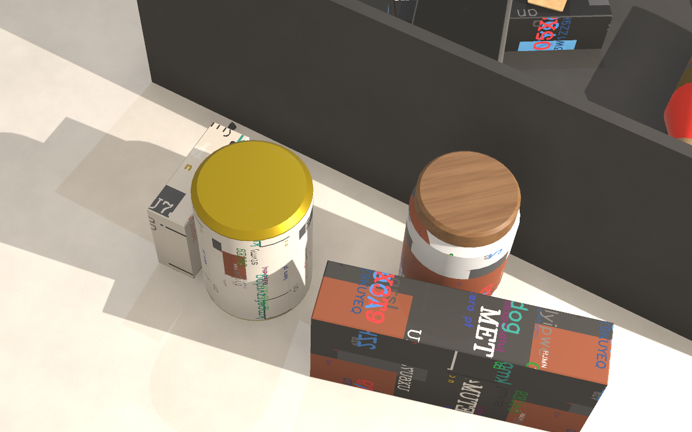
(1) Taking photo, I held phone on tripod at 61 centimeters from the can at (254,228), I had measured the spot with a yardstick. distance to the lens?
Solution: 61 centimeters
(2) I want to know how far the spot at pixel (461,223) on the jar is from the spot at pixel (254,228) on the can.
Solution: 12.2 centimeters
